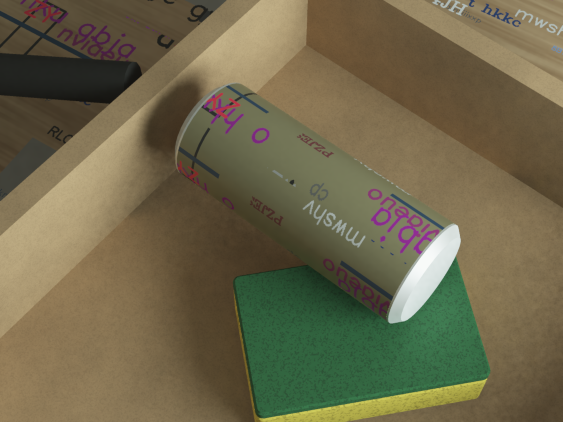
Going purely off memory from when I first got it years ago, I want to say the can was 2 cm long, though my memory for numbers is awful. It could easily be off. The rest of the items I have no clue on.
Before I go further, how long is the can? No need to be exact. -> About 14 cm
